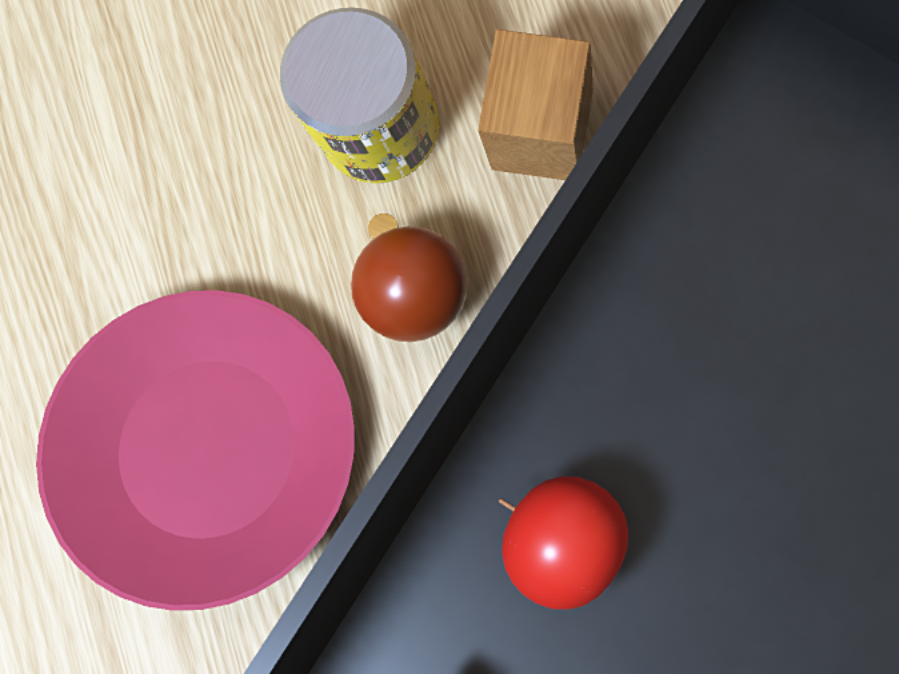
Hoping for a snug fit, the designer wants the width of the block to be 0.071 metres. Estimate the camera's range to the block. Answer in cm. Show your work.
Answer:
Physical size ~ 5.9 cm
Edge pixels: (485, 97), (588, 112)
Size in pixels = sqrt((588 - 485)**2 + (112 - 97)**2) = 104 px
Focal length ~ 1390 px
Distance = focal length * physical size / size in pixels = 1390 * 5.9 / 104 = 78.9 cm
